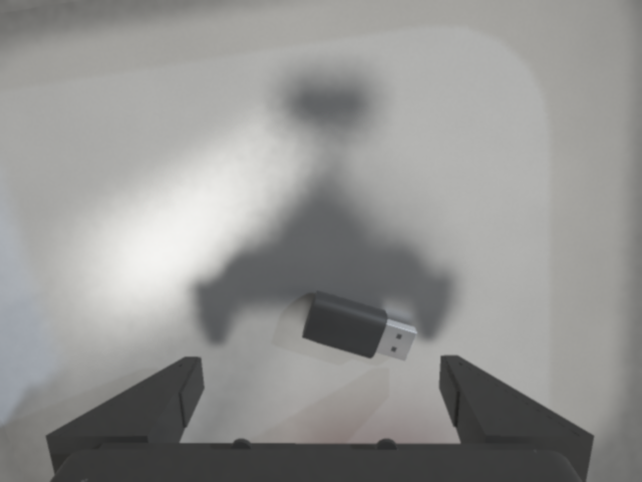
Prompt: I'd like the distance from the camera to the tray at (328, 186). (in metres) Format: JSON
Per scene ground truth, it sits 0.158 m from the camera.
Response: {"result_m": 0.158}

